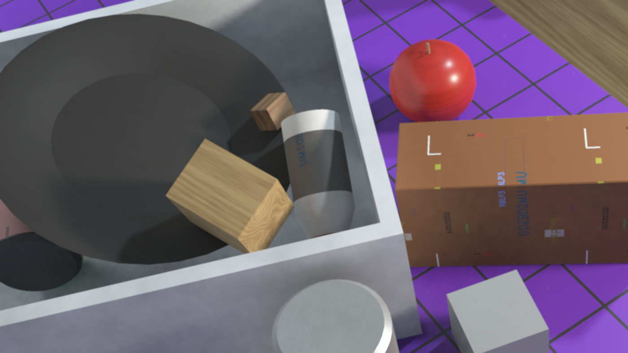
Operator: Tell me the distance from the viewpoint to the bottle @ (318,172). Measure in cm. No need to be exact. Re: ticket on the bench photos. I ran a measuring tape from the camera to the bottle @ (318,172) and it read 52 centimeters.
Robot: 52
